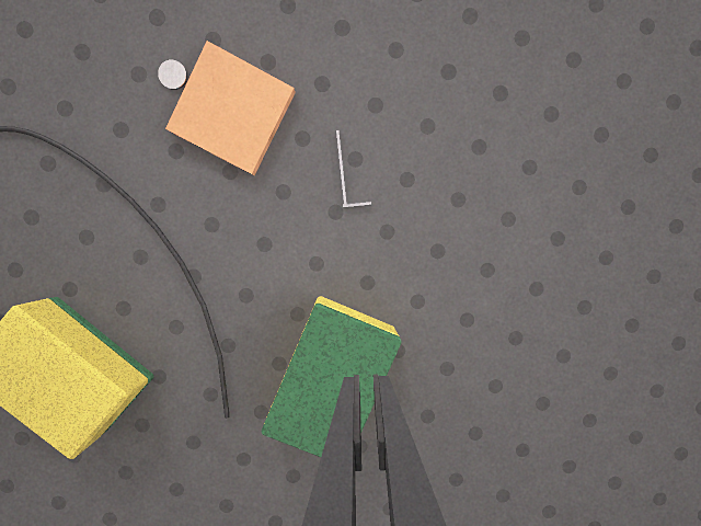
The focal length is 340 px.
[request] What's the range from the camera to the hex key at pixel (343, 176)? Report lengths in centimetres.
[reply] ~22.8 cm
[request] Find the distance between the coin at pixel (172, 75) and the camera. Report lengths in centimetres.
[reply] ~22.1 cm
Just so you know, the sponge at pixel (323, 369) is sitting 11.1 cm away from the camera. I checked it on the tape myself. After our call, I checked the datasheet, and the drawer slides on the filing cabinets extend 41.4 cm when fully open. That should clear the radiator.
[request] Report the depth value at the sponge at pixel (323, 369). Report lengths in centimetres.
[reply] 11.1 cm
